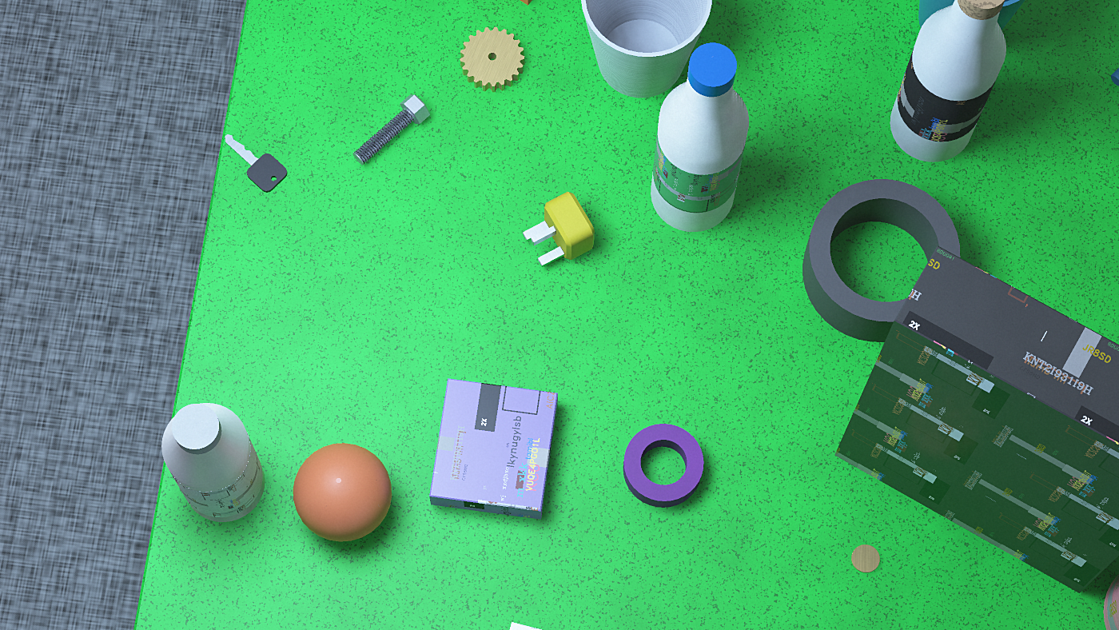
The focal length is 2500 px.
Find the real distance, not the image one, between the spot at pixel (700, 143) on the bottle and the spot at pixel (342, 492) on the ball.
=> roughly 33 centimeters
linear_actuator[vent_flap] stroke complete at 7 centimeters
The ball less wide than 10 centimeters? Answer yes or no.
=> yes
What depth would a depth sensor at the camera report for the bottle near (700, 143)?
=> roughly 164 centimeters
